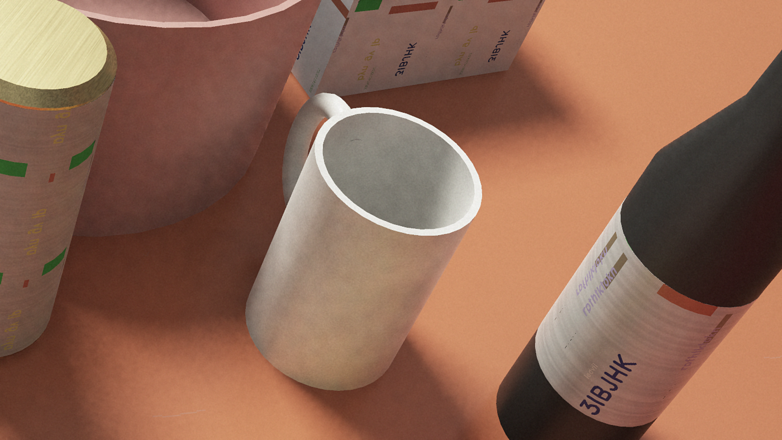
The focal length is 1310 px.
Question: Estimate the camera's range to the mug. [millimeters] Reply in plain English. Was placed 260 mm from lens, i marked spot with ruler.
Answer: That's 260 mm.

